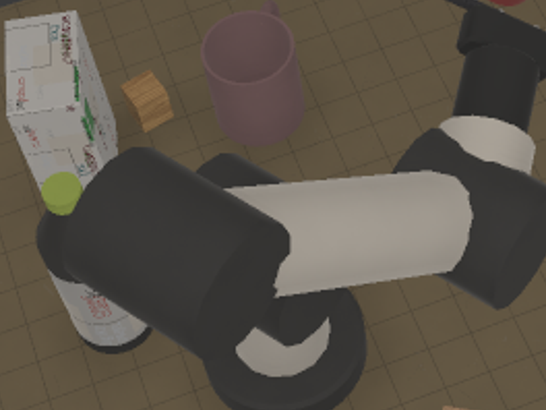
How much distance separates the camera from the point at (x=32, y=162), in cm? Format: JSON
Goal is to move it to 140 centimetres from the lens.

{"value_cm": 131.6}

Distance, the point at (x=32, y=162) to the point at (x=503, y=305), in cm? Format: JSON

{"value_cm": 41.5}

